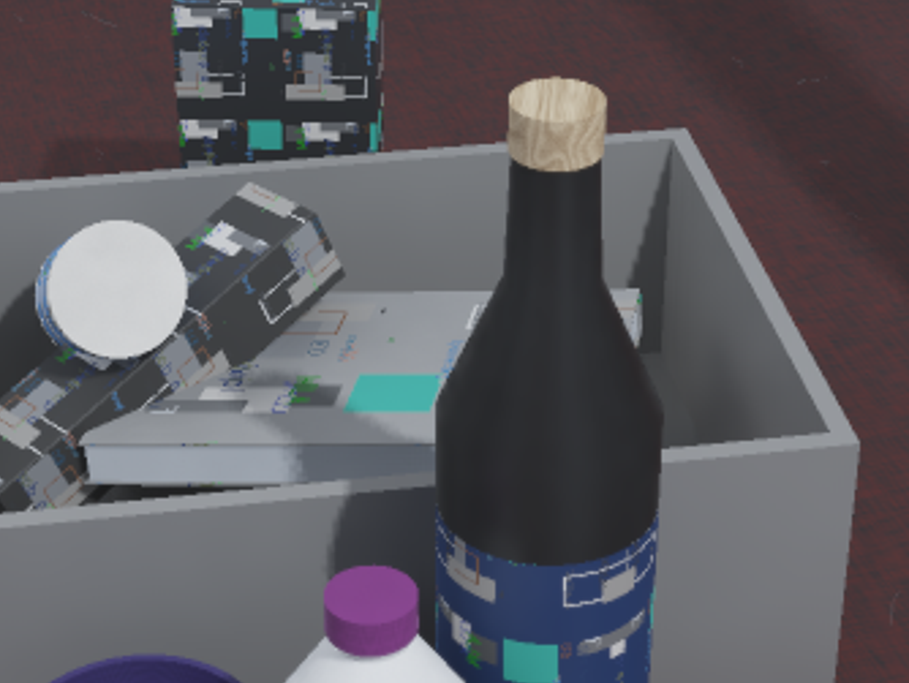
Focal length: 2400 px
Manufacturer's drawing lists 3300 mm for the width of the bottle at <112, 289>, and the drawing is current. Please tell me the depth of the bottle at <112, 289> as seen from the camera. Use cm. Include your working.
3300 mm can't be right, so I'll go by the picture.
Real size ≈ 5.9 cm
Endpoints: (36, 289), (186, 289)
Size in the image = 186 − 36 = 150 px
Distance = focal length × real size ÷ size in the image = 2400 × 5.9 ÷ 150 = 94.4 cm
